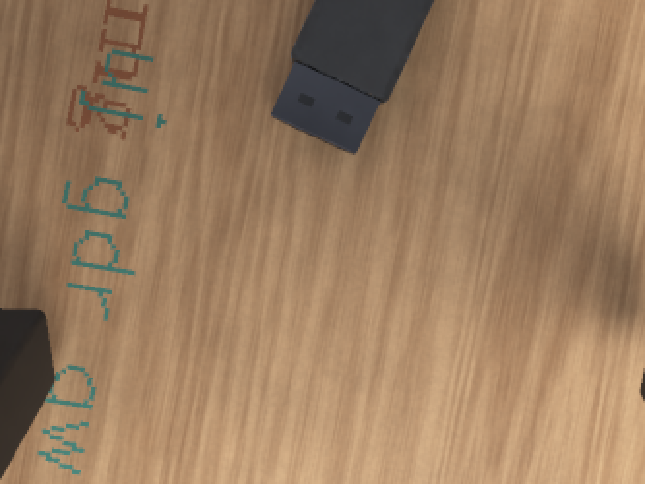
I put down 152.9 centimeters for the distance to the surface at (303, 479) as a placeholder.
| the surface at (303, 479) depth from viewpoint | 13.9 centimeters |
